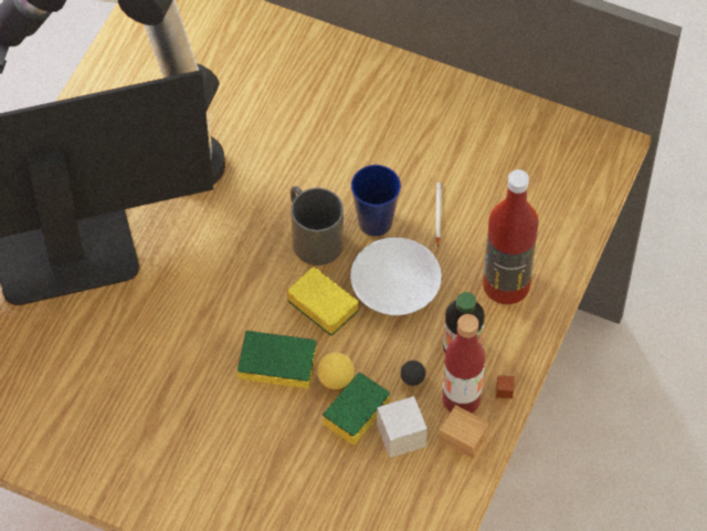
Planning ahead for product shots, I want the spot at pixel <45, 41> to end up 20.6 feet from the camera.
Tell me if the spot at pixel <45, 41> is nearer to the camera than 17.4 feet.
Yes.

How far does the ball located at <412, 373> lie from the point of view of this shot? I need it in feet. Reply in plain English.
Maybe 11.2 feet.

